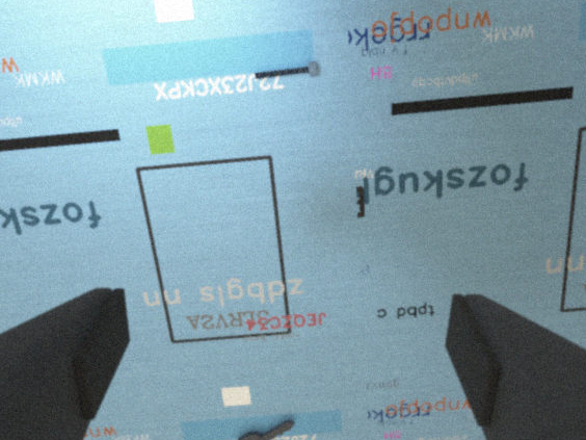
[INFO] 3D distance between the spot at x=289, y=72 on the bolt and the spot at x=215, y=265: 121 mm.
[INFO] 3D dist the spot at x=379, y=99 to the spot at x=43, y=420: 242 mm.
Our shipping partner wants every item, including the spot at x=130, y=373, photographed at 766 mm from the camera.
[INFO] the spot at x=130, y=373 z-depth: 356 mm.
